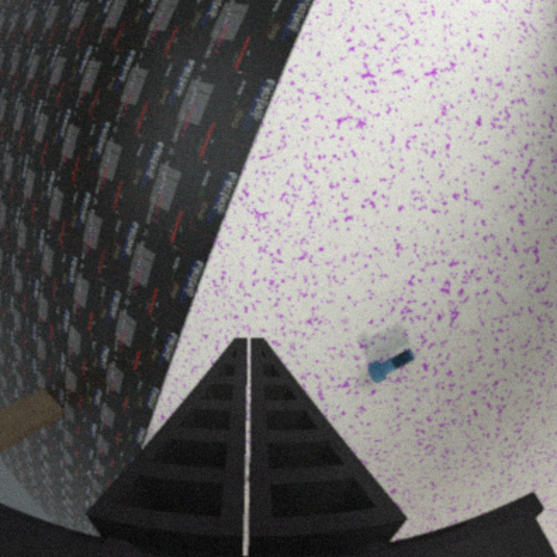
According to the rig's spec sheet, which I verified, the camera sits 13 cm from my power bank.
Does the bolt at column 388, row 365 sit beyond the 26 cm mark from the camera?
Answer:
No.
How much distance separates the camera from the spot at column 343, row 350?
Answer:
18.7 cm.
